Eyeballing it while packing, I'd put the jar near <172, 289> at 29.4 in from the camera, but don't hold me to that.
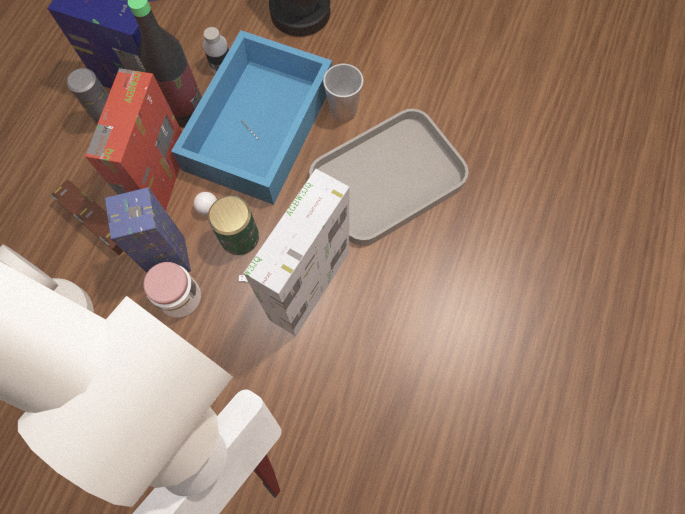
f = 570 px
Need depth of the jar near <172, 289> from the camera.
37.3 in
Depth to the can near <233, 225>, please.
38.2 in
